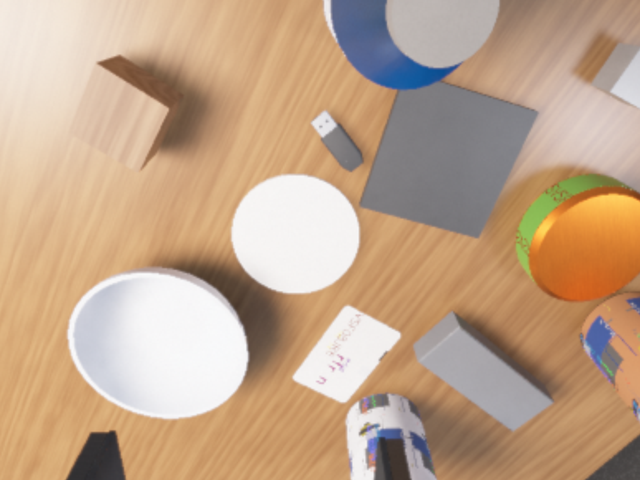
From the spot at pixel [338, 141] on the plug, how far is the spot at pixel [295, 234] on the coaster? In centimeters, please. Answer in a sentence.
The segment joining the spot at pixel [338, 141] on the plug and the spot at pixel [295, 234] on the coaster has a length of 7.2 centimetres.
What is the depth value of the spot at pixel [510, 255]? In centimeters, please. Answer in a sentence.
The depth at the spot at pixel [510, 255] is 39.8 centimetres.
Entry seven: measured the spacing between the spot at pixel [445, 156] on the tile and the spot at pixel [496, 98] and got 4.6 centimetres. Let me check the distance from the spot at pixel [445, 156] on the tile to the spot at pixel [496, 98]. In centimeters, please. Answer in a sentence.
Measured point to point, the spot at pixel [445, 156] on the tile and the spot at pixel [496, 98] are 4.6 centimetres apart.
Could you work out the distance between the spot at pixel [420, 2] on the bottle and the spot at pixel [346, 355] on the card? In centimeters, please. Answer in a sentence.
As the crow flies, the spot at pixel [420, 2] on the bottle to the spot at pixel [346, 355] on the card is 32 centimetres.
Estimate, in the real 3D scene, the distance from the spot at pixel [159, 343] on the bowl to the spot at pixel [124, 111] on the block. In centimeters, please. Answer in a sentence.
From the spot at pixel [159, 343] on the bowl to the spot at pixel [124, 111] on the block it is 19.4 centimetres.
